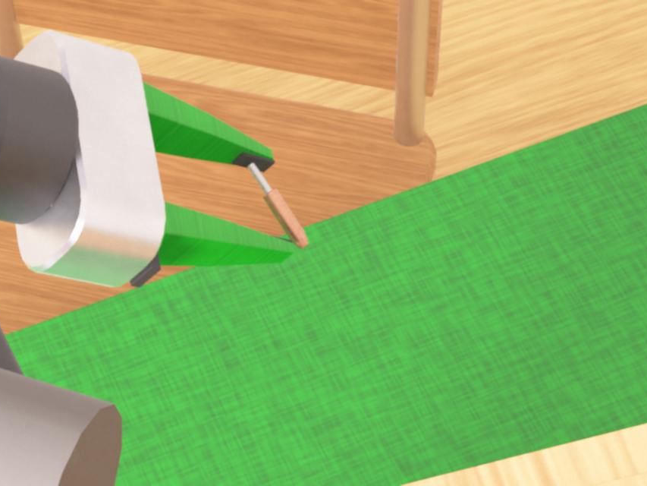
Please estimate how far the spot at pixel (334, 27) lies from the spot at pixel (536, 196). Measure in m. 0.498 m
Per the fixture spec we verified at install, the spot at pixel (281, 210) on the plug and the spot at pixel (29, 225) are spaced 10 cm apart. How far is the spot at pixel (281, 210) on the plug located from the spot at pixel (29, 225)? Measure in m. 0.1 m
